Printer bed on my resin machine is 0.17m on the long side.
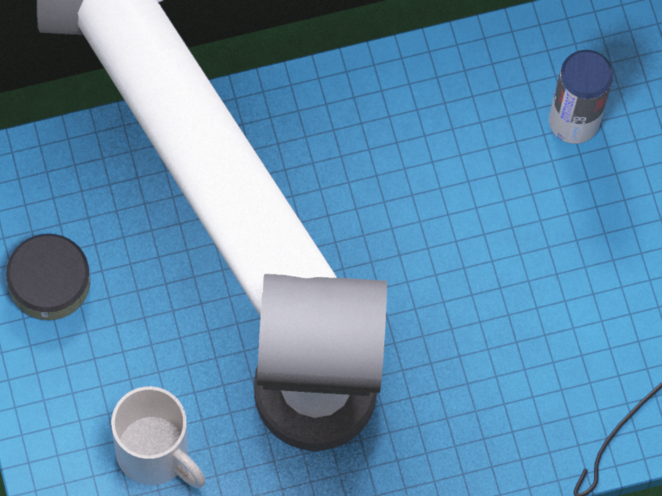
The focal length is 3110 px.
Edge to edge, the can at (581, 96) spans 0.05m.
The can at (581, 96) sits 3.12m from the camera.
